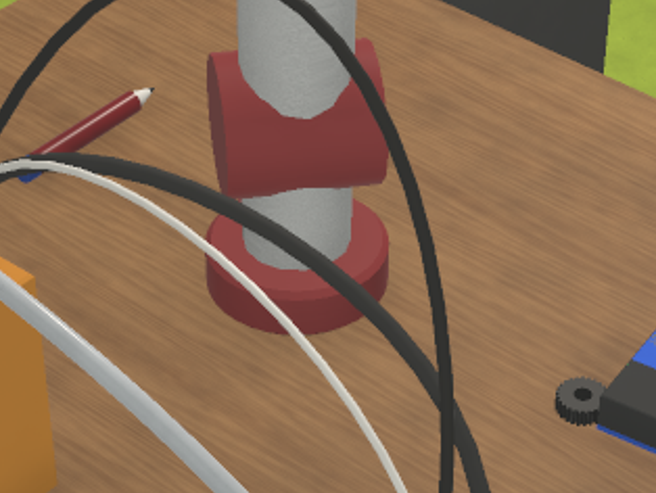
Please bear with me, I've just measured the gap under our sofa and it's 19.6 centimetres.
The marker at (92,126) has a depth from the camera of 145.3 centimetres.
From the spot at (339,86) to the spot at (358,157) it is 4.4 centimetres.
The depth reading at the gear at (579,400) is 125.7 centimetres.
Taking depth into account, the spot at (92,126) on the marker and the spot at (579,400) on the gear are 40.2 centimetres apart.
